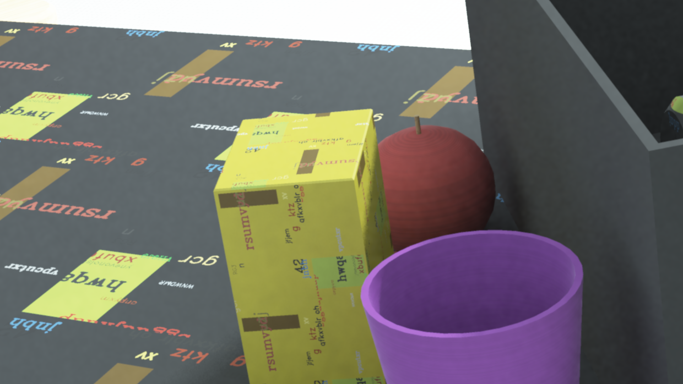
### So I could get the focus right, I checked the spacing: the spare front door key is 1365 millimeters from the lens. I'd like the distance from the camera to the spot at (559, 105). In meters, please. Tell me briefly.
Roughly 0.862 metres from the viewpoint.

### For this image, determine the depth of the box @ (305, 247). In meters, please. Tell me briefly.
Maybe 0.855 metres.

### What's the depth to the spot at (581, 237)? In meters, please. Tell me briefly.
Roughly 0.869 metres from the viewpoint.

